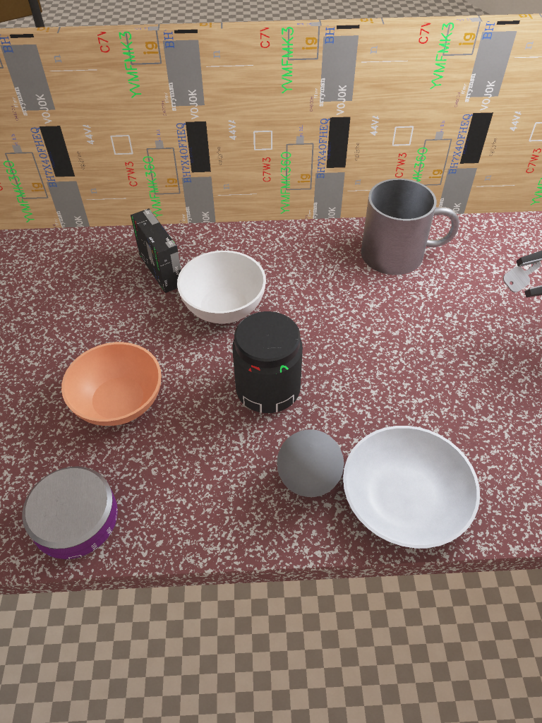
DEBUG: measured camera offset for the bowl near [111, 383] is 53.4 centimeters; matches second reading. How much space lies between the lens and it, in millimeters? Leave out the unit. 534
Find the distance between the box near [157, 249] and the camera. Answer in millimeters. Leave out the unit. 565
